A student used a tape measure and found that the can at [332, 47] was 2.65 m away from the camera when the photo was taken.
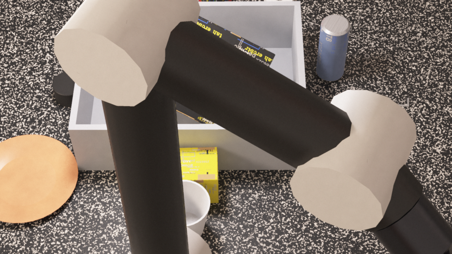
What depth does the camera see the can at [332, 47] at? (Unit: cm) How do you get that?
Distance ~ 265.0 cm (as stated)
Answer: 265.0 cm
